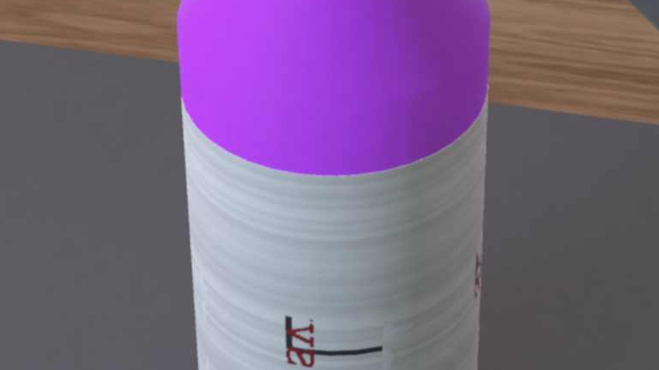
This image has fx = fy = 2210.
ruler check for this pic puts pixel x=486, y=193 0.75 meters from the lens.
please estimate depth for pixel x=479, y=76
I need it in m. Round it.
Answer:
0.56 meters
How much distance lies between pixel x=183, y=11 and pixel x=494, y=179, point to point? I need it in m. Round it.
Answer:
0.22 meters
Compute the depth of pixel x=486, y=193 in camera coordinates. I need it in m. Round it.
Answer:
0.75 meters
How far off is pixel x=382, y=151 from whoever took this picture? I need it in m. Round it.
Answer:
0.55 meters
